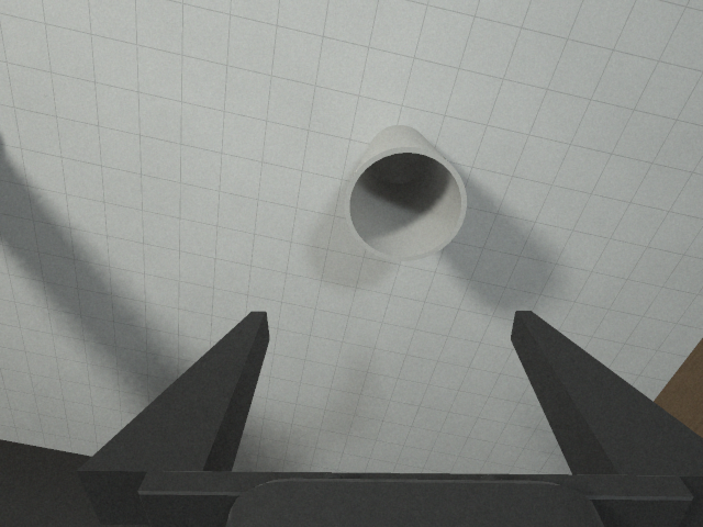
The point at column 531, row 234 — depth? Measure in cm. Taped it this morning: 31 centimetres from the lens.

31 cm

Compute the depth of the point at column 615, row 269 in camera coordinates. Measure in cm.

About 31.9 cm

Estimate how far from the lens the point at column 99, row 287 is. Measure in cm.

About 35.5 cm

